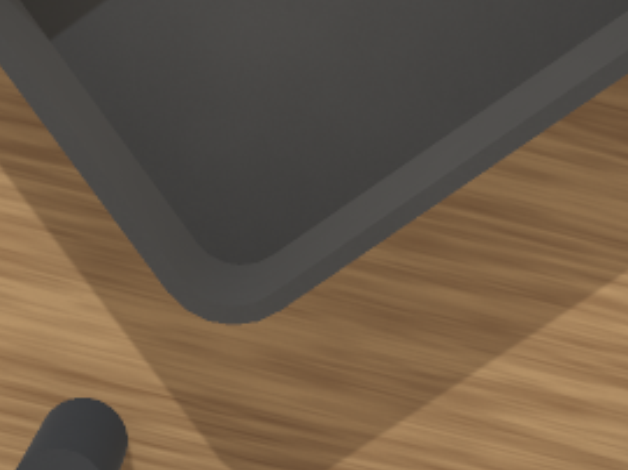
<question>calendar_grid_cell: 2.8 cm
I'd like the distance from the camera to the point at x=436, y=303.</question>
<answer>Roughly 24.2 cm.</answer>
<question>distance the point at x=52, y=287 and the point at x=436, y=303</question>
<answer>Roughly 7.6 cm.</answer>
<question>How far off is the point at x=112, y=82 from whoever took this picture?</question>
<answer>Roughly 22.9 cm.</answer>
